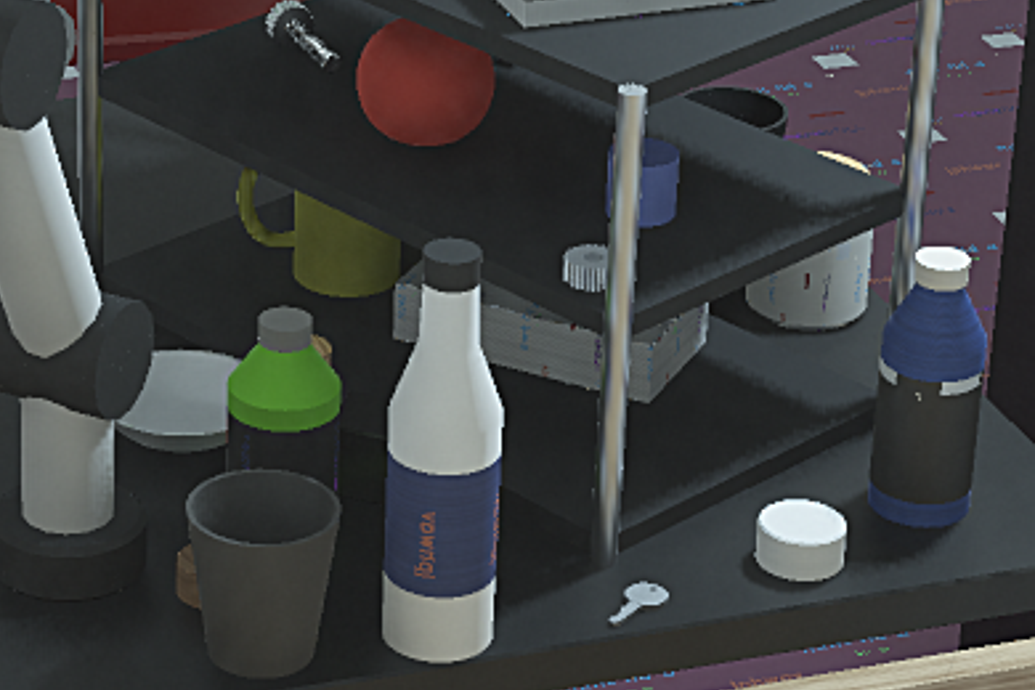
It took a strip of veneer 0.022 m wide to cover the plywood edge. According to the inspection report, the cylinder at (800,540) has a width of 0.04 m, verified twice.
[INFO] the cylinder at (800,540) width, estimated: 0.04 m.
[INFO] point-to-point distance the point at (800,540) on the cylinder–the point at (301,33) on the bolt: 0.4 m.
